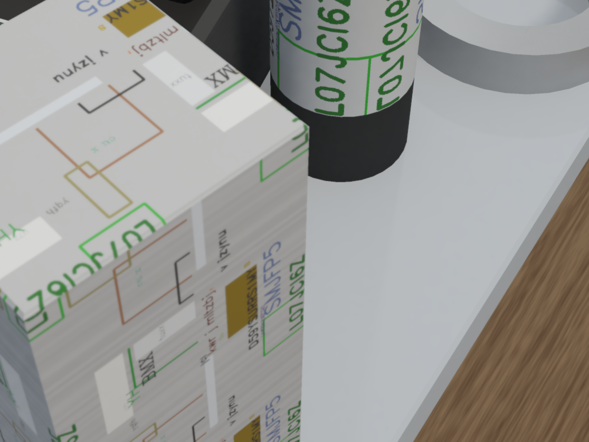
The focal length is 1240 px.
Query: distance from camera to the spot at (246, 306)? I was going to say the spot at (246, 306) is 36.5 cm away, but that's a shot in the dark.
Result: Its depth is about 28.6 cm.
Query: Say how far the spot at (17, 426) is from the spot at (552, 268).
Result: Roughly 113.5 cm.
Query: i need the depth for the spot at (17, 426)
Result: Depth: 28.7 cm.
